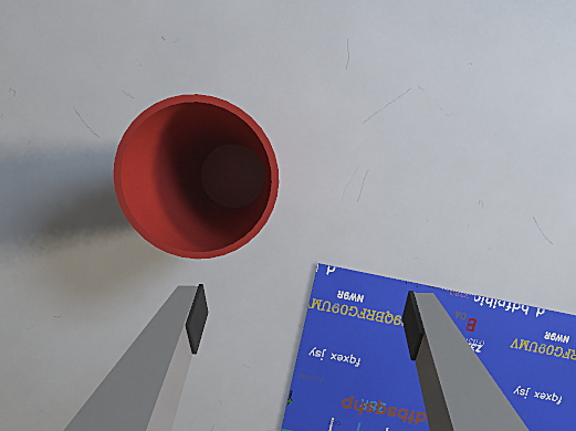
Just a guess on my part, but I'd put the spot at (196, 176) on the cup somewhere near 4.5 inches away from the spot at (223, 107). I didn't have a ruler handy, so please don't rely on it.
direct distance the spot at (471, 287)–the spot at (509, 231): 1.8 inches
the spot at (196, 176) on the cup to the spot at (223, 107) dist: 3.8 inches
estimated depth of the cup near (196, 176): 9.9 inches
